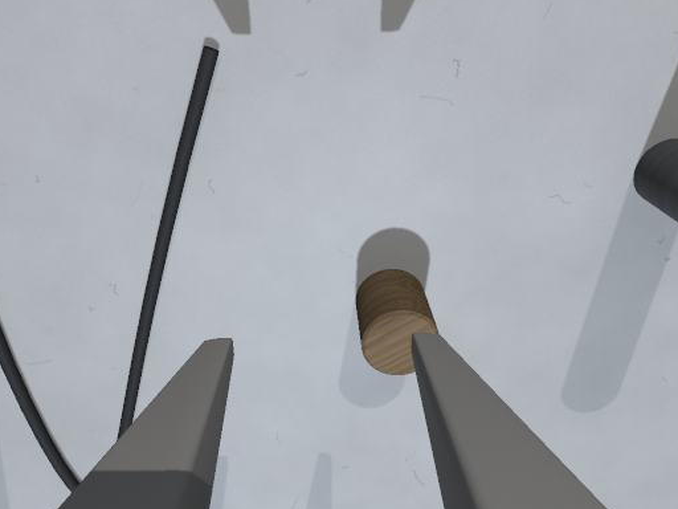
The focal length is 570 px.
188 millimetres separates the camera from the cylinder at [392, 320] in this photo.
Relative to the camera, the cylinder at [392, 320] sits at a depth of 188 millimetres.
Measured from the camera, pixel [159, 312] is 219 millimetres away.
